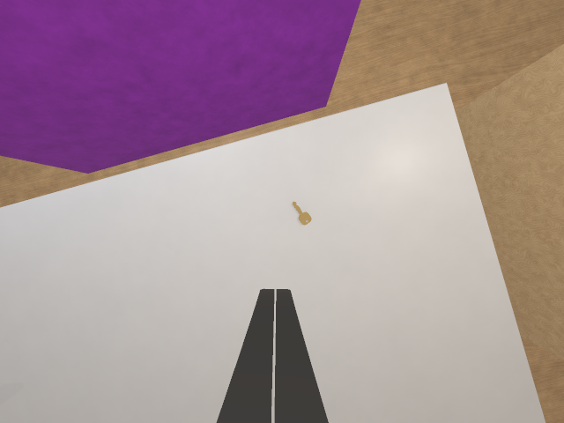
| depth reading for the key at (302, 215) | 37 cm |
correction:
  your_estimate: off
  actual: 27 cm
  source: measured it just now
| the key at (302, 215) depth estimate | 27 cm |
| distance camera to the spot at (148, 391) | 28 cm |
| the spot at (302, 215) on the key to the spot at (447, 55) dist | 101 cm |
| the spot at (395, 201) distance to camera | 27 cm |
